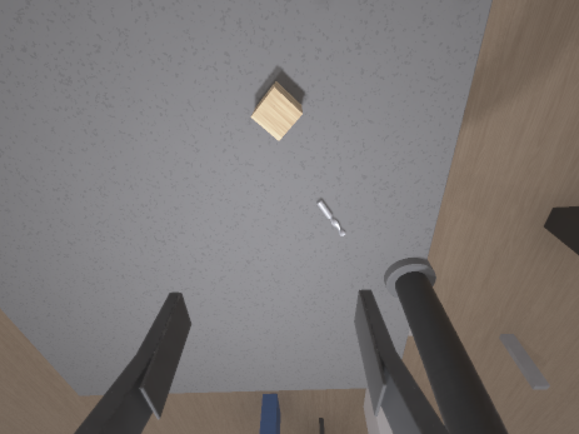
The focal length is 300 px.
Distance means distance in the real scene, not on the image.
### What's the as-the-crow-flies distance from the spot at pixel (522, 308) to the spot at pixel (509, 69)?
~157.6 centimeters

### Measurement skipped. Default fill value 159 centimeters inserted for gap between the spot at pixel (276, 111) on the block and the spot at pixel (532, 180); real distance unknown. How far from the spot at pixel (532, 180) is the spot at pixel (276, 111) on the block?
~165.1 centimeters

